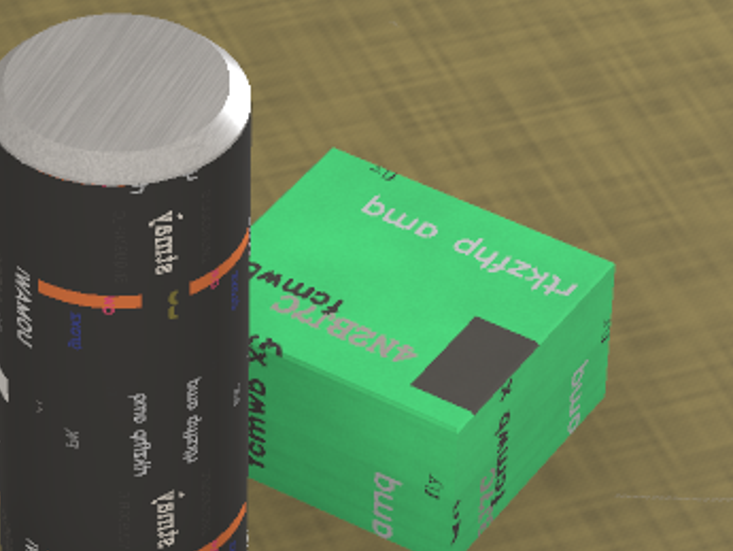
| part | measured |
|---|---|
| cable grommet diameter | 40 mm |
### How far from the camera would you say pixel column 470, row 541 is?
981 mm

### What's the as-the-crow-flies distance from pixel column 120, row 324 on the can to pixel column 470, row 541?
123 mm

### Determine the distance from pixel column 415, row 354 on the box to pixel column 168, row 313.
90 mm

